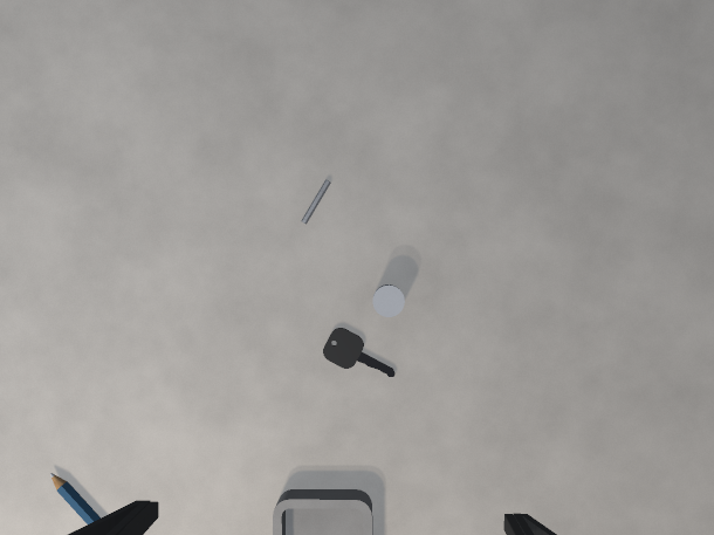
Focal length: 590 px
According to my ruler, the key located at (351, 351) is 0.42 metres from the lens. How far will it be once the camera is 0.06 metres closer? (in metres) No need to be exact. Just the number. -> 0.36
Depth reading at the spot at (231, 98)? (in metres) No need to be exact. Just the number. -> 0.43
